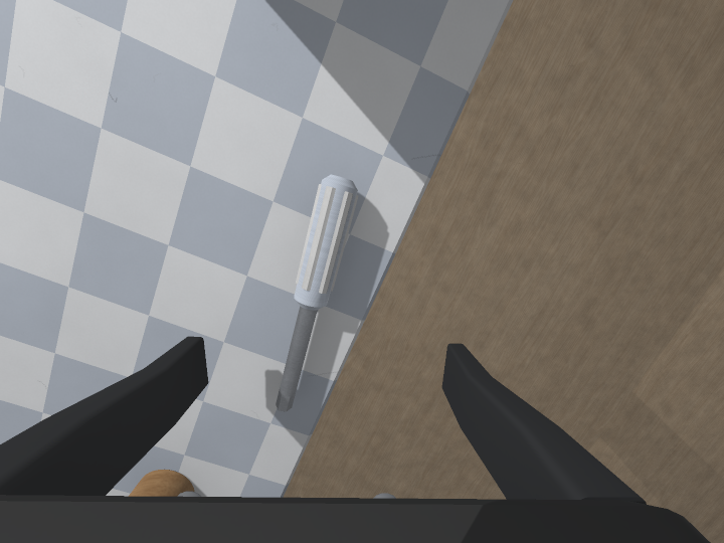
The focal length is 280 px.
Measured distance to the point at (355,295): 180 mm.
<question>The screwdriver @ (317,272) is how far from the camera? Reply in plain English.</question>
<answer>The screwdriver @ (317,272) sits 154 mm from the camera.</answer>
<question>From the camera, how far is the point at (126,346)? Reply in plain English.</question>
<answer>Relative to the camera, the point at (126,346) sits at a depth of 183 mm.</answer>
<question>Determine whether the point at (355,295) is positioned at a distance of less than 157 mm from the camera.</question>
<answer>no</answer>
